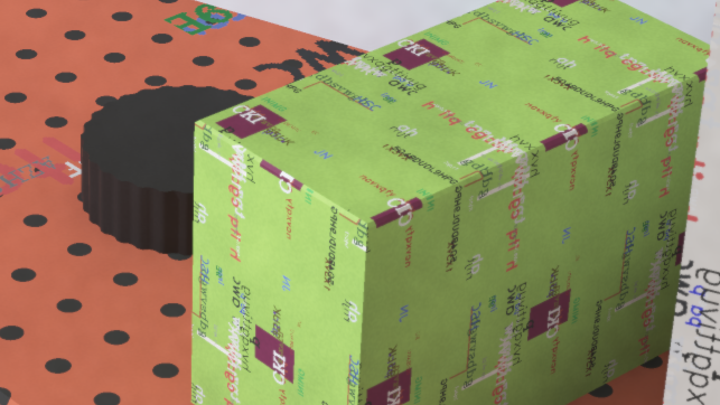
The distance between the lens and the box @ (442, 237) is 22.5 in.
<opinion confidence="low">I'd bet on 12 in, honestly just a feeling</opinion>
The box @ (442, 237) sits 22.5 in from the camera.
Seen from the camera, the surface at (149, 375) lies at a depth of 25.2 in.
